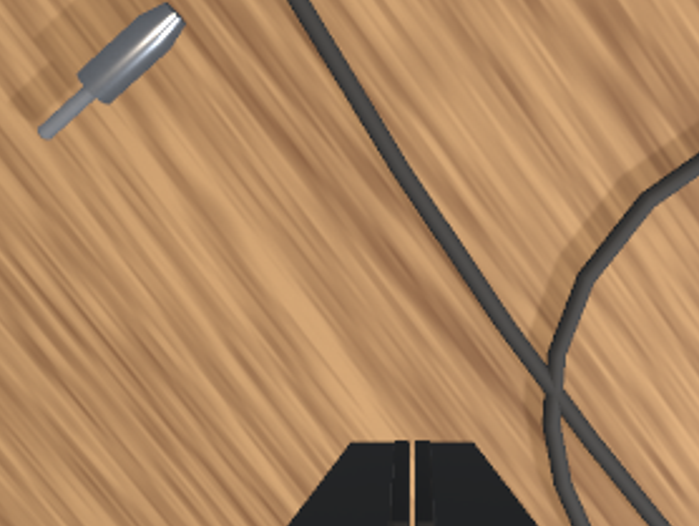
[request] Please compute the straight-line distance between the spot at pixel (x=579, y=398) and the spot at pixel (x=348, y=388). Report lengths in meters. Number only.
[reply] 0.062
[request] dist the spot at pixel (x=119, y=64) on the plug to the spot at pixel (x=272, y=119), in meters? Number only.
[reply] 0.038
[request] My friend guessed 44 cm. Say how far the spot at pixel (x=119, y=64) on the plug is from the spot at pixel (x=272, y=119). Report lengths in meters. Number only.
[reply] 0.038
